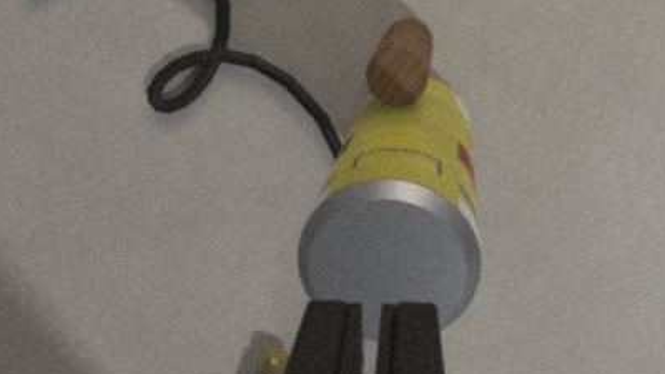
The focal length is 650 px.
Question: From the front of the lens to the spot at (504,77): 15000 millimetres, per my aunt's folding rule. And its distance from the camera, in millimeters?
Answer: I think there's been a mix-up: it looks like 289 millimetres, not 15000 millimetres.

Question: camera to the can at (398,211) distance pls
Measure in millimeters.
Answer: 177 millimetres.

